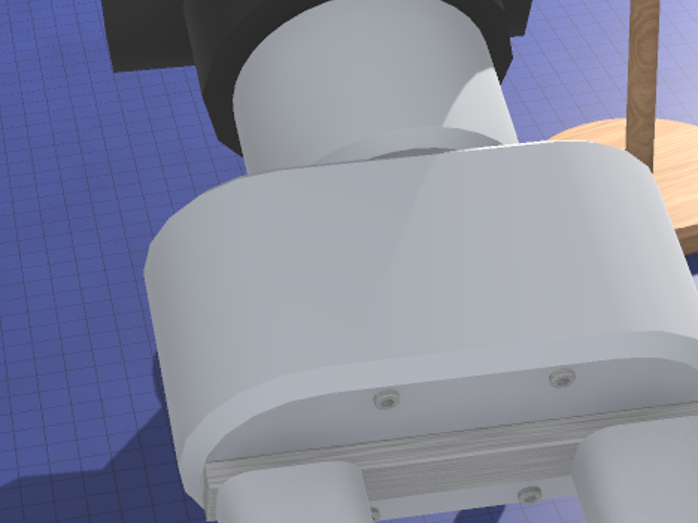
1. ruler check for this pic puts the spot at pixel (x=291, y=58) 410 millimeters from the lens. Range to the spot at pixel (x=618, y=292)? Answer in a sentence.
That's 373 millimeters.
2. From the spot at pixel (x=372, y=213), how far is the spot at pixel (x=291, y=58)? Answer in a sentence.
I get 46 millimeters.
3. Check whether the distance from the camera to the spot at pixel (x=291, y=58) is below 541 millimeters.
Yes.
